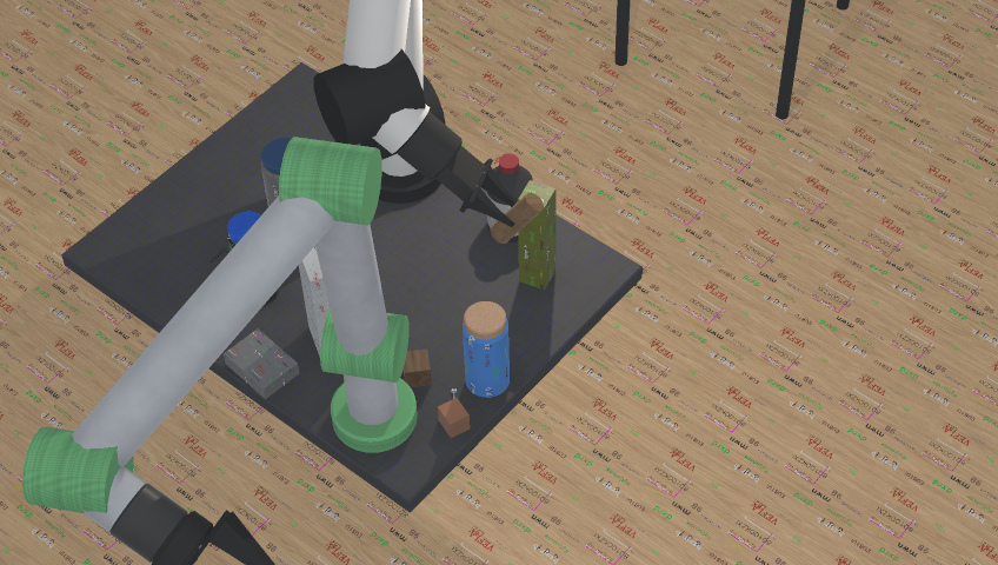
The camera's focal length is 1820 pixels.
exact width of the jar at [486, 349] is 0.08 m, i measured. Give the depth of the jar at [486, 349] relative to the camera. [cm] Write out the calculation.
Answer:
True size ≈ 8.0 cm (from the question)
Edge pixels: (464, 350), (509, 348)
Apparent size = √((509 − 464)² + (350 − 348)²) = 45 px
Depth = focal length × true size ÷ apparent size = 1820 × 8.0 ÷ 45 = 323.6 cm
